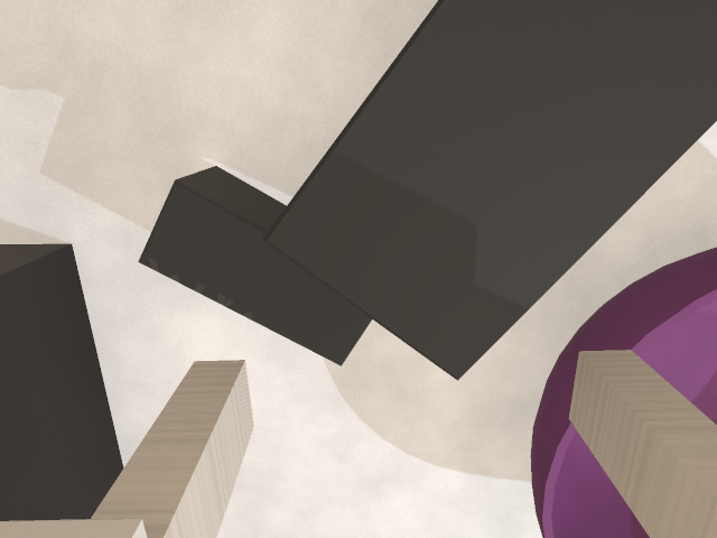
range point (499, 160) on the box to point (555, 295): 134 mm
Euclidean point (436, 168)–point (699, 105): 45 mm
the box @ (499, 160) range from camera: 78 mm
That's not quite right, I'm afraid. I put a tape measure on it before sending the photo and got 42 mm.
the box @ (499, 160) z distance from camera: 42 mm
